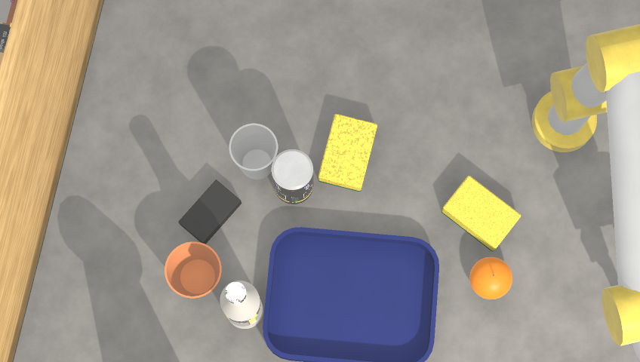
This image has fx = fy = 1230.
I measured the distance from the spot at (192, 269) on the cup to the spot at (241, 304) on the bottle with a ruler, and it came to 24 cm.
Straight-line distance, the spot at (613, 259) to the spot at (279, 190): 59 cm.
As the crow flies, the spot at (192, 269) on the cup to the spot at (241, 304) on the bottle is 24 cm.
